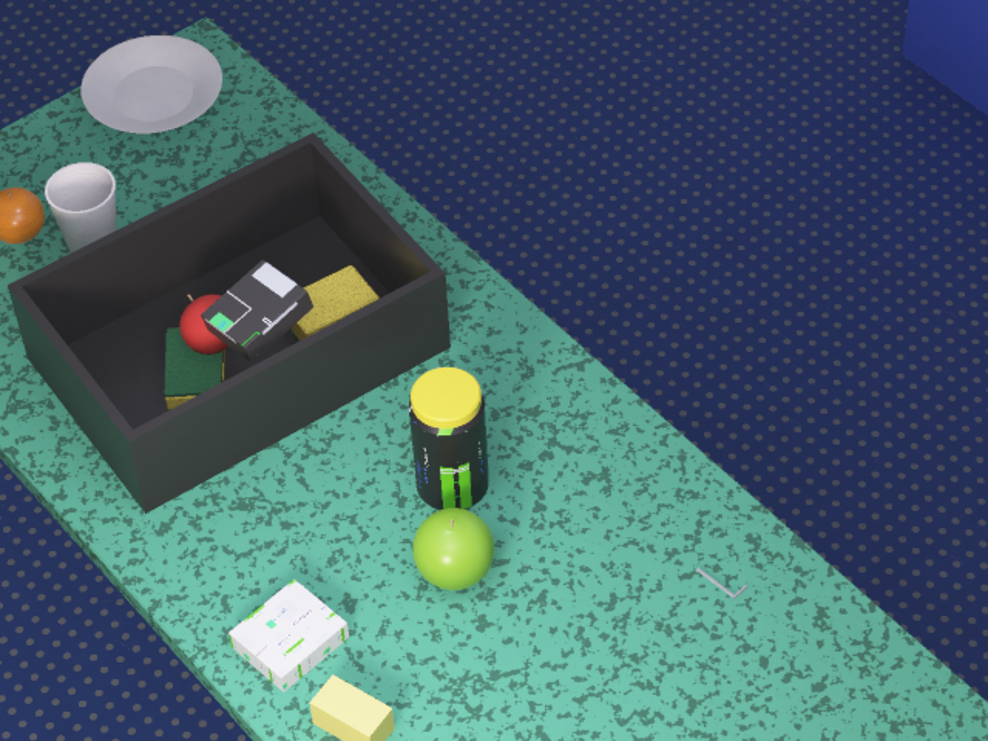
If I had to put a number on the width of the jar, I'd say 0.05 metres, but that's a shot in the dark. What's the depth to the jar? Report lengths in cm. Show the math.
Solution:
Physical span: about 7.2 cm
Edge pixels: (412, 440), (485, 436)
Span in pixels = sqrt((485 - 412)^2 + (440 - 436)^2) = 73 px
Focal length: about 2480 px
Distance from the camera = focal length * physical span / span in pixels = 2480 * 7.2 / 73 = 244.6 cm
